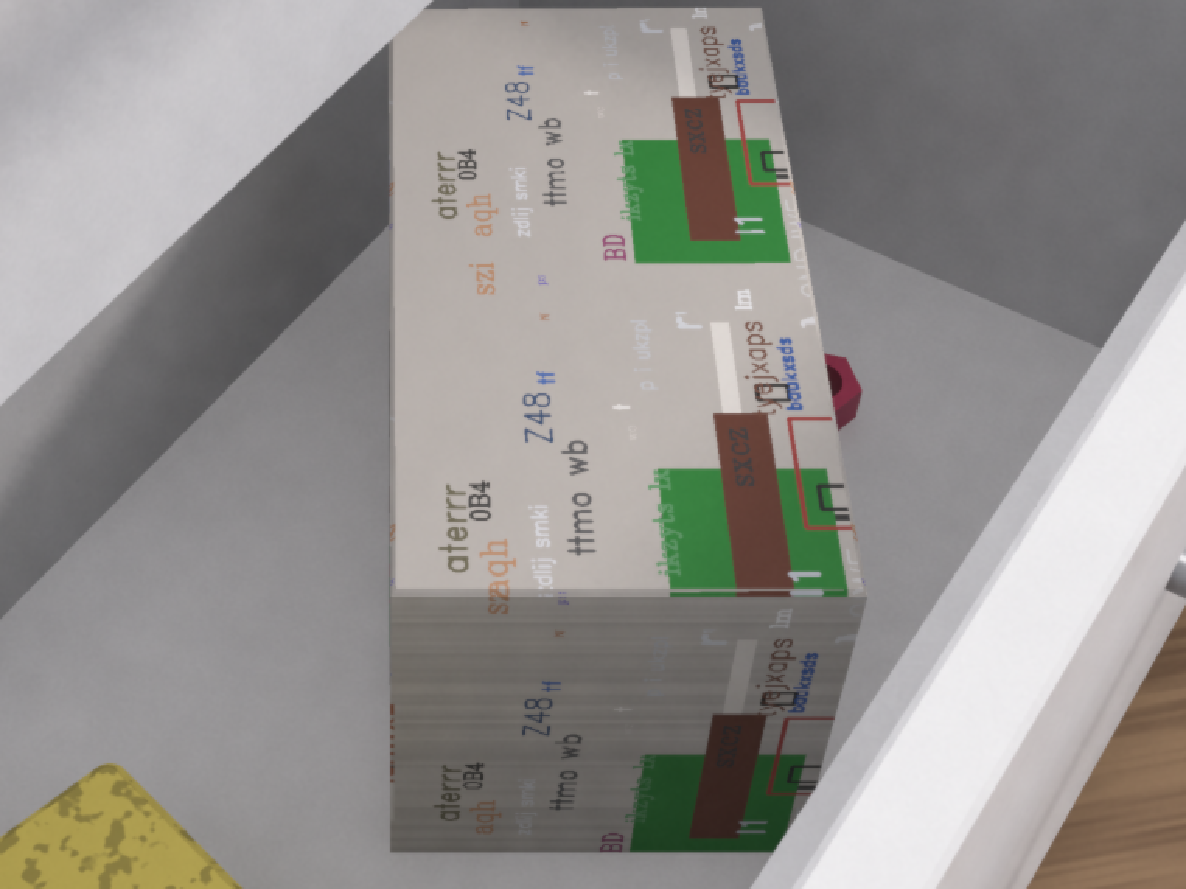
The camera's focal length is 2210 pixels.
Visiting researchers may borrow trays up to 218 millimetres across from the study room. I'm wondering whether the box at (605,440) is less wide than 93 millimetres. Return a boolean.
true
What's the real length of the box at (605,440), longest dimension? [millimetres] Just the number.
159
